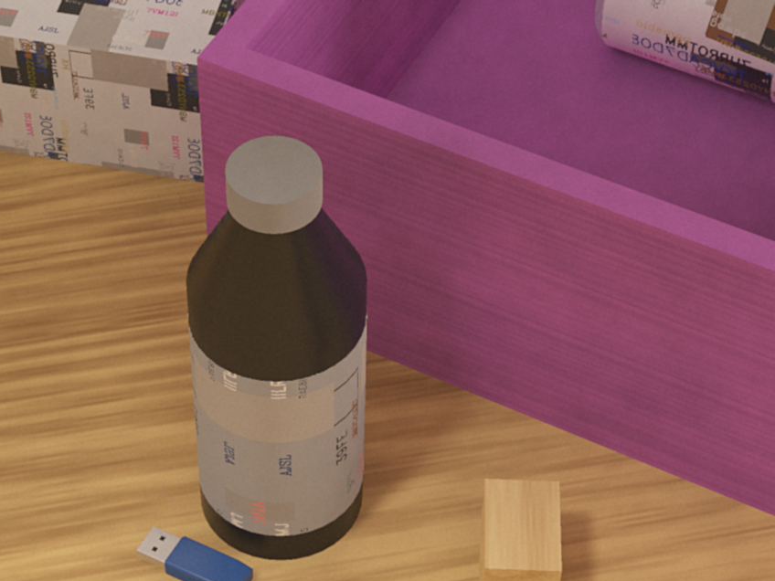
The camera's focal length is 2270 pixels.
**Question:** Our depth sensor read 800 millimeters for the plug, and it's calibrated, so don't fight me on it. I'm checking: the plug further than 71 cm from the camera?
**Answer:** yes

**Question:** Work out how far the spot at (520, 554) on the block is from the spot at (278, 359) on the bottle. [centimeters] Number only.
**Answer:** 11.3

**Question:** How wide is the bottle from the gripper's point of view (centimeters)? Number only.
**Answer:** 5.8

